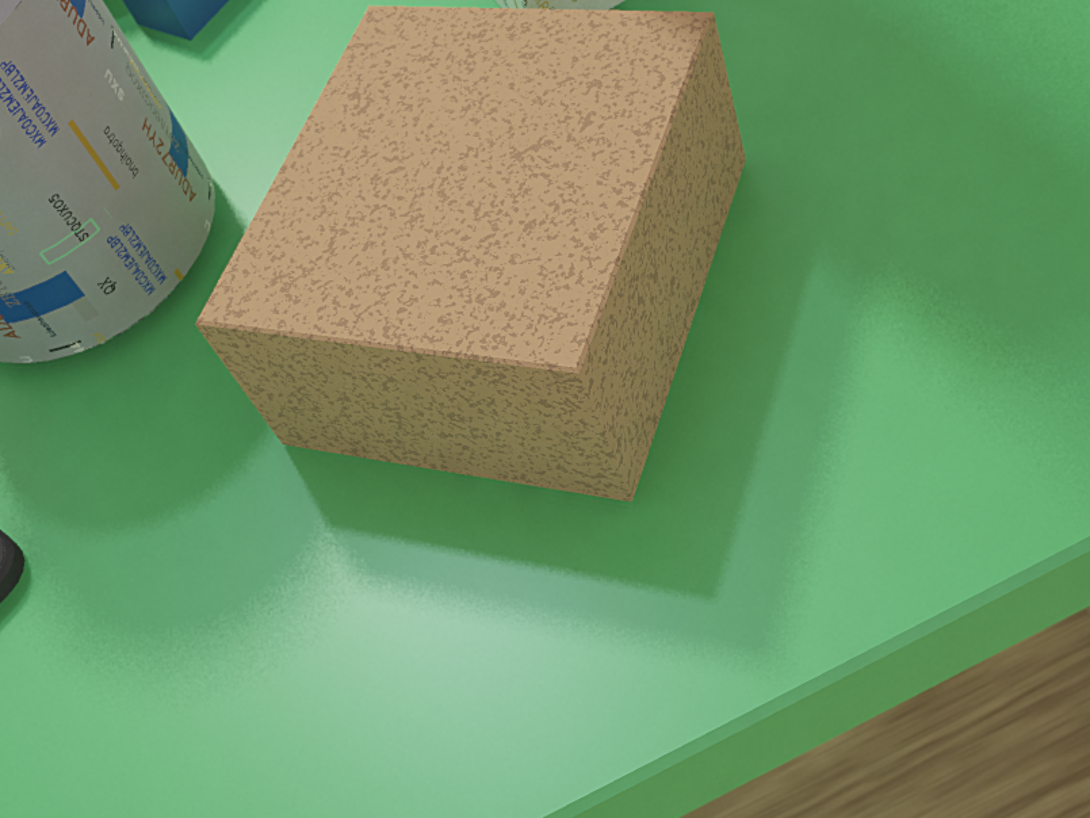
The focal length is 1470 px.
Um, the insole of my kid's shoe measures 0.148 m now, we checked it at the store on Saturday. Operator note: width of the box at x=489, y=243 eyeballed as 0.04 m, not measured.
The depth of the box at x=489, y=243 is 0.329 m.
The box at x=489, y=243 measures 0.111 m across.
